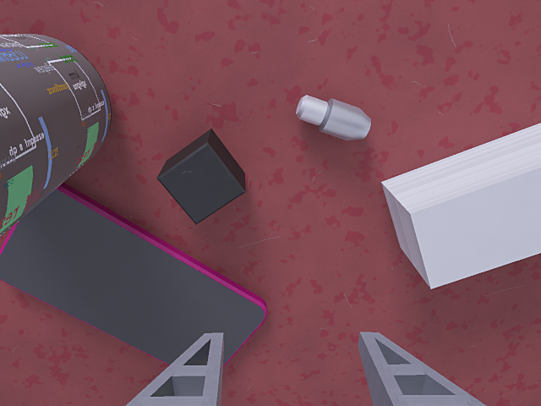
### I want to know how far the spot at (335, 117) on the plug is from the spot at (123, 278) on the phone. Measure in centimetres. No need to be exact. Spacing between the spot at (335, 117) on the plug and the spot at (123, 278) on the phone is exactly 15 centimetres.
15

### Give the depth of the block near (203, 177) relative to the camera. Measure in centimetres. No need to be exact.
19

